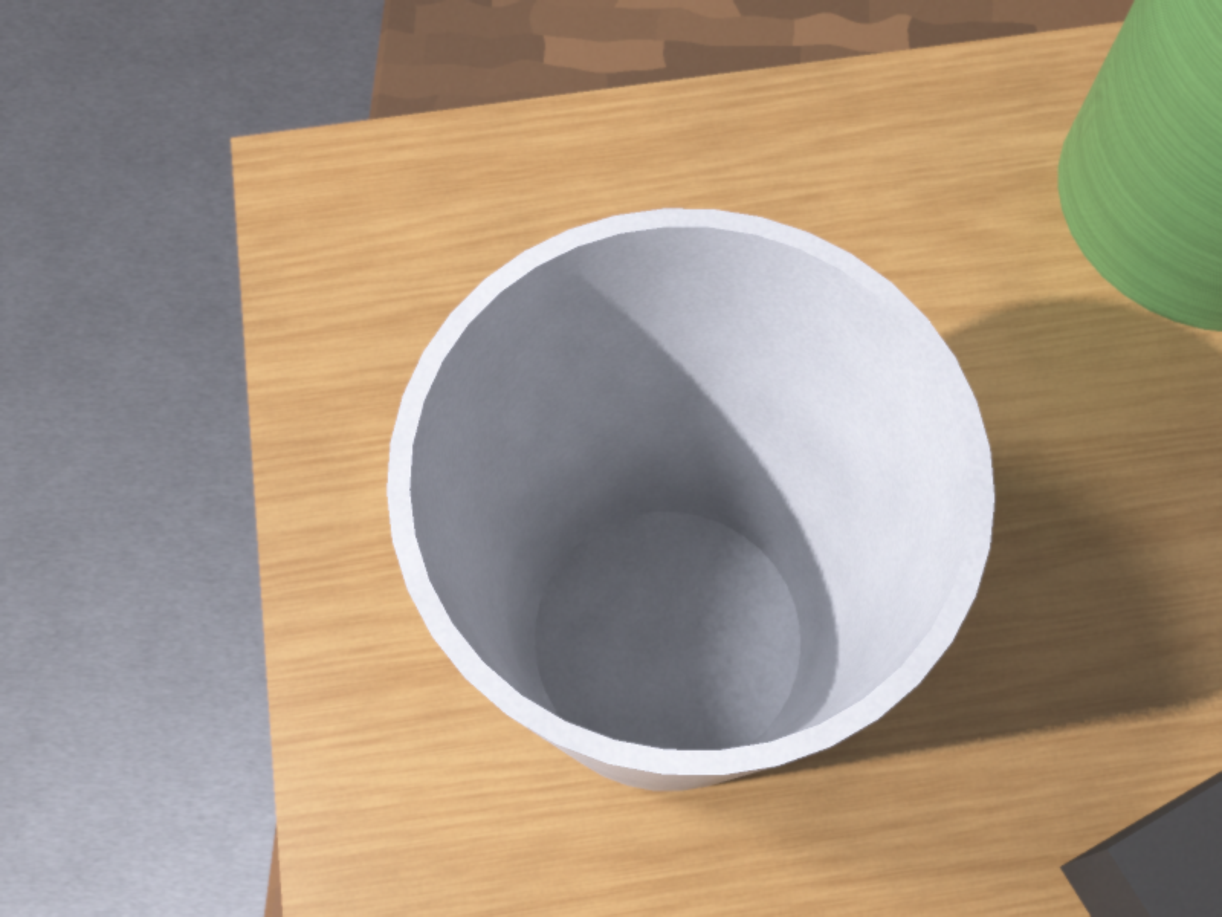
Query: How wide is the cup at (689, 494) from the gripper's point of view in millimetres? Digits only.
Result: 80
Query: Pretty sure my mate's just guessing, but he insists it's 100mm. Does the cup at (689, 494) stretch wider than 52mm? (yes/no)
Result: Yes.
